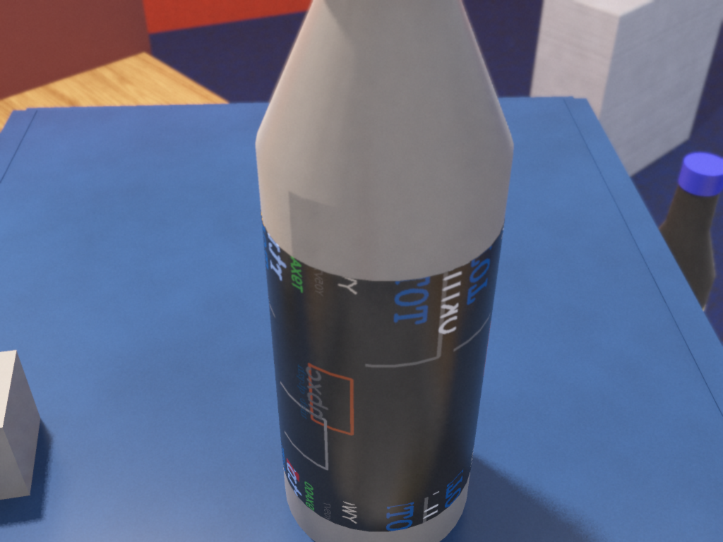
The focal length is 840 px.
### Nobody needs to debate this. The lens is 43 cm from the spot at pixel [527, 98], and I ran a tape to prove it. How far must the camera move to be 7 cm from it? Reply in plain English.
That would be 36 cm.

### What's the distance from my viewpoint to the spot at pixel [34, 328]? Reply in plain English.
29.6 cm.

